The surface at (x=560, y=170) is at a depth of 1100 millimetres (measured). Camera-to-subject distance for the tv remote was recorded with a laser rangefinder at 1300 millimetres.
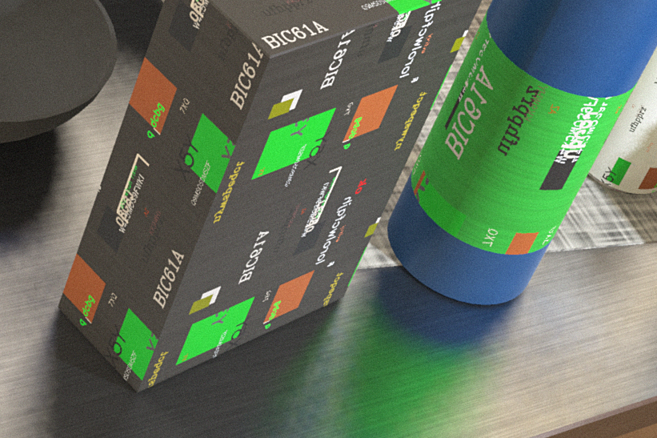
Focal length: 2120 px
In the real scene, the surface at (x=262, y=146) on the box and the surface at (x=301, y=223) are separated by 92 millimetres, point to point.
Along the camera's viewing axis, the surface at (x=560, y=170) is 1100 millimetres out.
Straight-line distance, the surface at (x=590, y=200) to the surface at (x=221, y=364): 302 millimetres.
